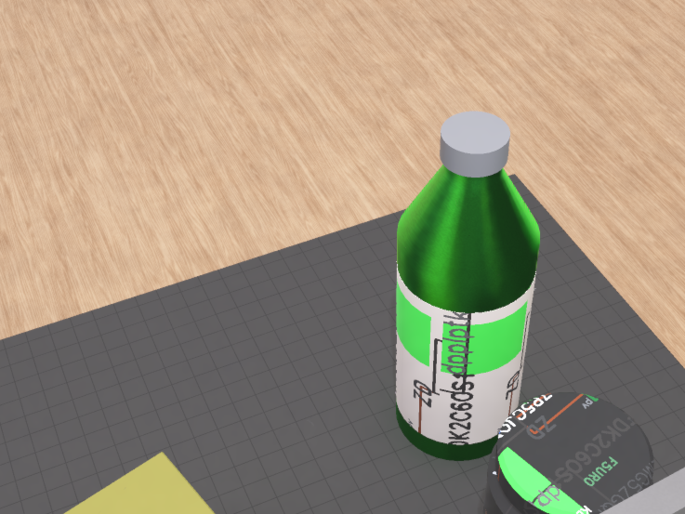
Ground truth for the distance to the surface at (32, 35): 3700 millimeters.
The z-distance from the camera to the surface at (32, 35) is 3700 millimeters.
